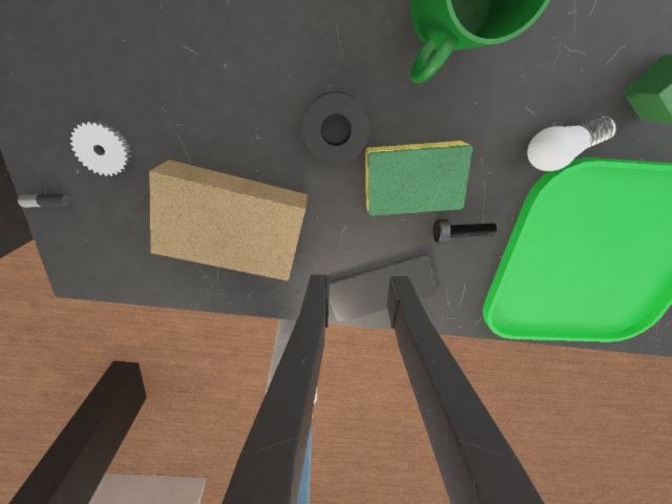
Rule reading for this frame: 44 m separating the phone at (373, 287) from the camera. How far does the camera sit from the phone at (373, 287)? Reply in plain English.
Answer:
I think there's been a mix-up: it looks like 44 centimeters, not 44 m.
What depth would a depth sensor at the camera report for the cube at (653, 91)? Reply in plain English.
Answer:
Approximately 30 centimeters.
